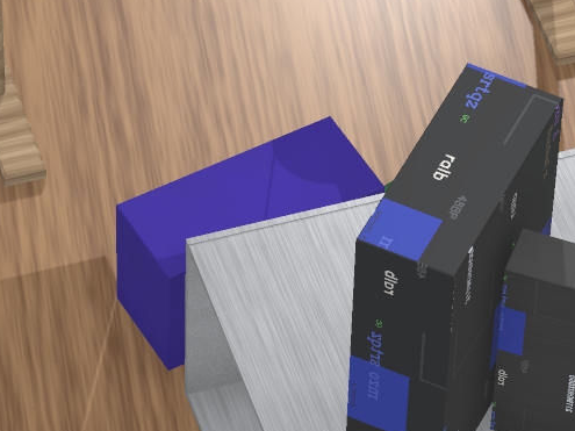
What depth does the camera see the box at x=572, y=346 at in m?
2.74
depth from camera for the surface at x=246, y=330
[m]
2.87
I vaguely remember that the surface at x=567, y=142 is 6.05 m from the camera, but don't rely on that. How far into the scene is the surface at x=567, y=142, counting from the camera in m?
3.19
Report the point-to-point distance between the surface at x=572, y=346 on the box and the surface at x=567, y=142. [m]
0.47
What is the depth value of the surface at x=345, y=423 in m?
2.83
